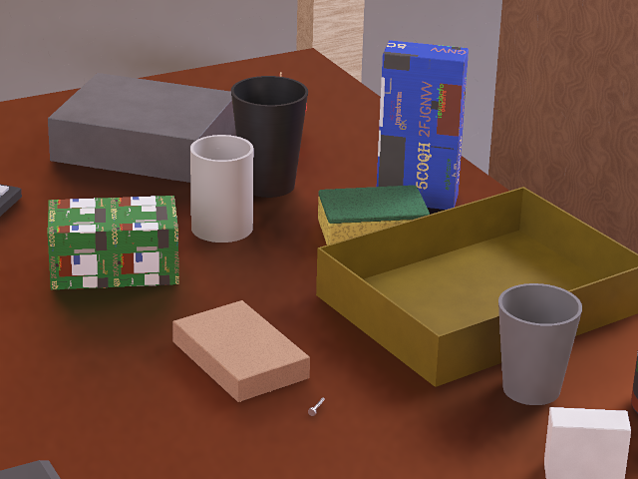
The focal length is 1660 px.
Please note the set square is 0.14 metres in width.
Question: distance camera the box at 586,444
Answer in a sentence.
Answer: In camera coordinates, the box at 586,444 has a depth of 1.35 metres.

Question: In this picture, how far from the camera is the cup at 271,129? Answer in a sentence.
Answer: The depth at the cup at 271,129 is 1.77 metres.

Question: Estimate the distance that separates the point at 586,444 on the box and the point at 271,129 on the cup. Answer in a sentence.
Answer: A string stretched from the point at 586,444 on the box to the point at 271,129 on the cup would measure 0.57 metres.

